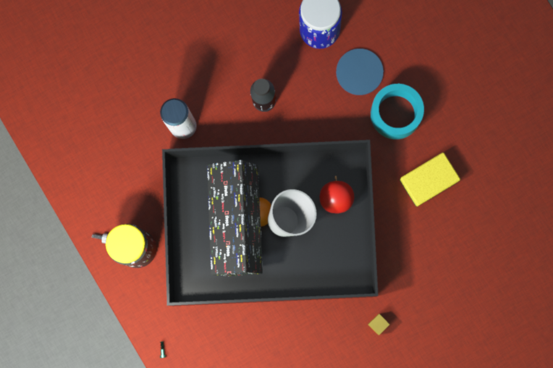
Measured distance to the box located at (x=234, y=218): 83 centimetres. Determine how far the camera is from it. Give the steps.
Depth ≈ 83.0 cm (your figure)
No estimate is needed, so the answer is 83.0 cm.
